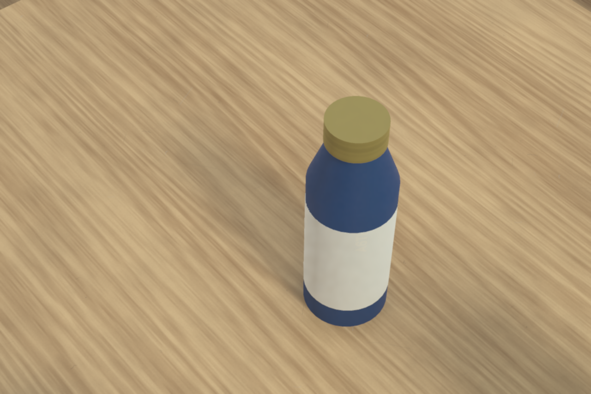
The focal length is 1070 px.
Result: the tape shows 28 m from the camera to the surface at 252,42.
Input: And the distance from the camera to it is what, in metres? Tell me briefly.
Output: Roughly 0.71 m. The 28 m figure must have the wrong number or unit.
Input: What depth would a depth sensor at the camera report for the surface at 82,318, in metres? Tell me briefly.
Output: Around 0.564 m.
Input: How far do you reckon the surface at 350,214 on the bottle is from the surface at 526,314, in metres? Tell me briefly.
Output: roughly 0.135 m
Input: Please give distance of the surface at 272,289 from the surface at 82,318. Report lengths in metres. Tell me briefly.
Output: Just about 0.102 m.
